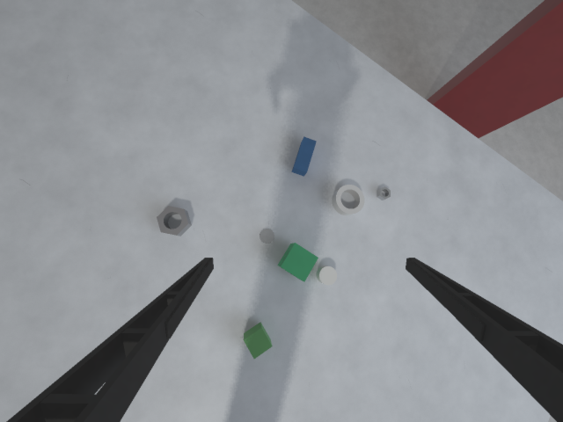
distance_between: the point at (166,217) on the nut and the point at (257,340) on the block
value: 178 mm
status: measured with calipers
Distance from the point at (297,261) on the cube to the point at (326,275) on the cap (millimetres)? 48
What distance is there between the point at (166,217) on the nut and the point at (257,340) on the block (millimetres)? 178
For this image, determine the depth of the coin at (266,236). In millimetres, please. 313
